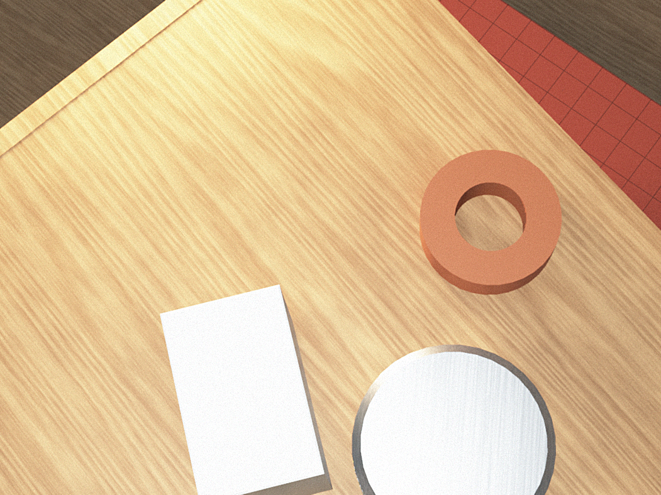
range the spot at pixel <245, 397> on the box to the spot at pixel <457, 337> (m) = 0.12
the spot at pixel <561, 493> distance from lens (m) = 0.57
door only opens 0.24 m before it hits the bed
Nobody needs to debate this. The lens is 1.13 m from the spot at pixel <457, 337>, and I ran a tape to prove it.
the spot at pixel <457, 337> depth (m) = 1.13
